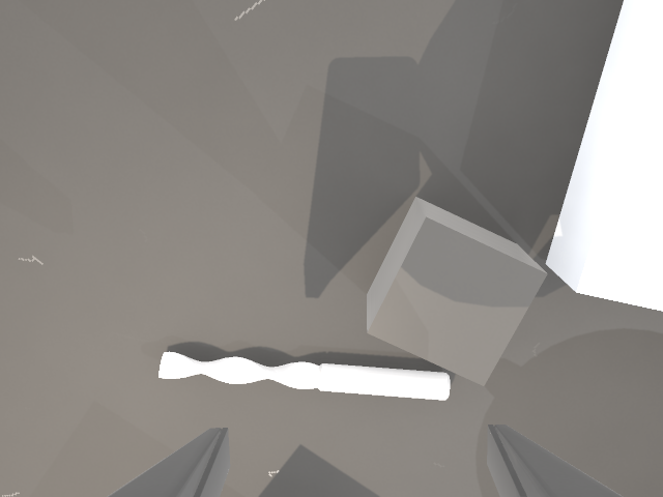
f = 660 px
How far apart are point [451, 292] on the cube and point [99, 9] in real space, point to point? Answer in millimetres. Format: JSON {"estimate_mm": 120}
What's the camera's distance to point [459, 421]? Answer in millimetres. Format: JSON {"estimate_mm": 200}
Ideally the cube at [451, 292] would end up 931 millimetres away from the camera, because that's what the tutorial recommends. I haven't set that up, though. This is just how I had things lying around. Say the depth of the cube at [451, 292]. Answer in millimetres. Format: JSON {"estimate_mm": 158}
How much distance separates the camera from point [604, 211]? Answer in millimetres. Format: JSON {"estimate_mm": 154}
